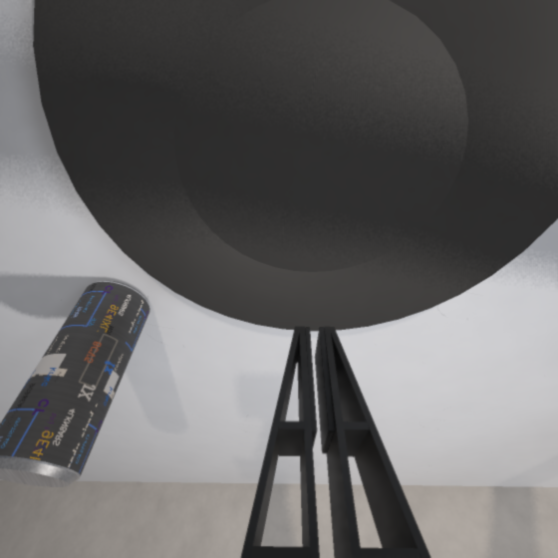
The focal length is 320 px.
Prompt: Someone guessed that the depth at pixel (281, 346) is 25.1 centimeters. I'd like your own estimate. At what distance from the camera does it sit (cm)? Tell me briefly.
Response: Close to 31.5 centimeters.

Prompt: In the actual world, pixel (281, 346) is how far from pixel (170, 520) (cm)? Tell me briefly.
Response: Estimated: 73.7 centimeters.

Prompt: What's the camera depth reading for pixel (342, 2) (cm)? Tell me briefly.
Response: Depth: 12.3 centimeters.

